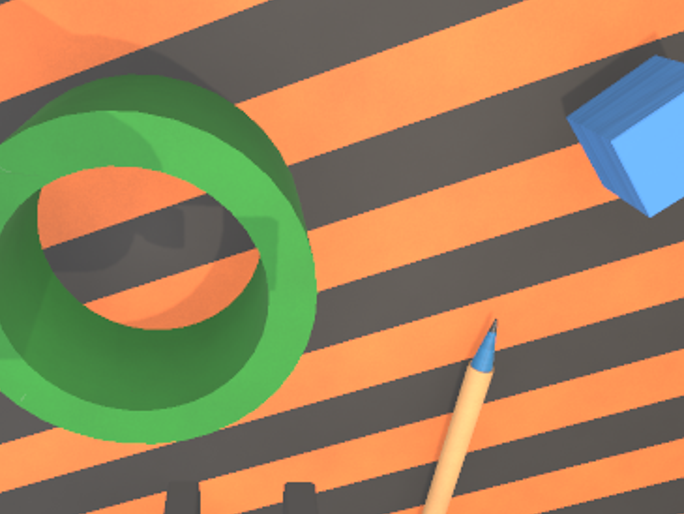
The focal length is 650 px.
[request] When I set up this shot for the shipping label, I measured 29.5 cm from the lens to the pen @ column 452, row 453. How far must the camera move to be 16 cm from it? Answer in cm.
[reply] 13.5
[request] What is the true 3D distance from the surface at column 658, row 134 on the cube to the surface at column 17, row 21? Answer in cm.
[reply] 20.4
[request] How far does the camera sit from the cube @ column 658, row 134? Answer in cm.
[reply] 21.9
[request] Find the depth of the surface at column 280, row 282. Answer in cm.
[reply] 19.8
